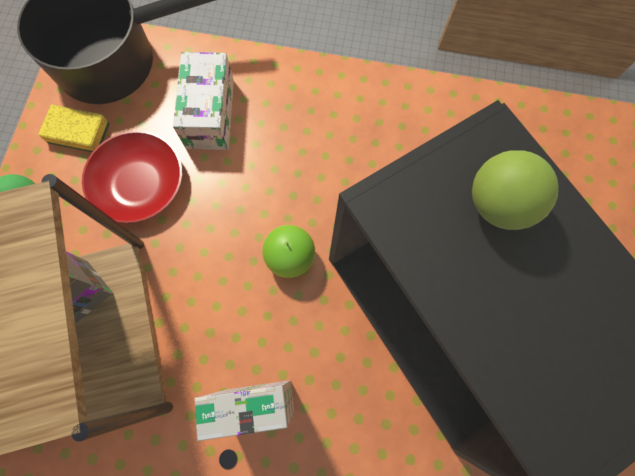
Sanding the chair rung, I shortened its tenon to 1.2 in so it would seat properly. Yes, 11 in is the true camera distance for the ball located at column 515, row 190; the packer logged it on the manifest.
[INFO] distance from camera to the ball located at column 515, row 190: 11 in
